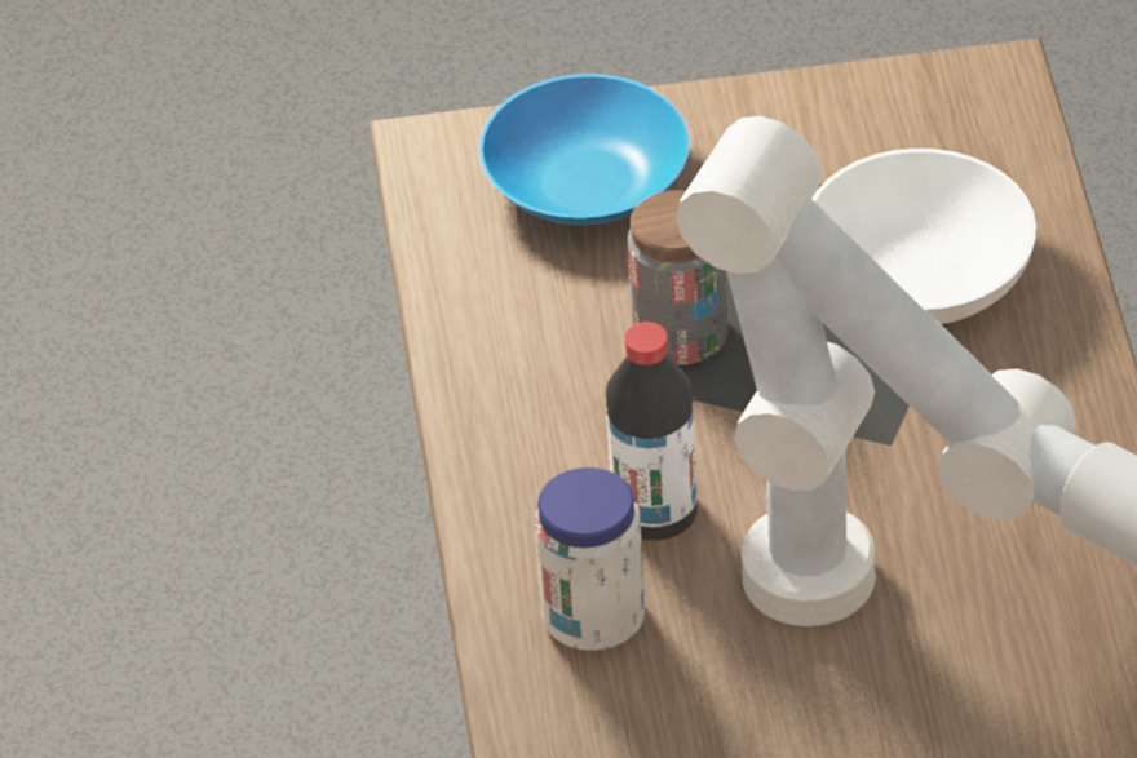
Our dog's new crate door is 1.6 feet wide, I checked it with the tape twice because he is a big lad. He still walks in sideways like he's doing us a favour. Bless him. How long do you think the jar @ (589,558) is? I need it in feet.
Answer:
Looks like 0.4 feet.
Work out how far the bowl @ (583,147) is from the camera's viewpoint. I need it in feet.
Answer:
The bowl @ (583,147) sits about 13.8 feet away.
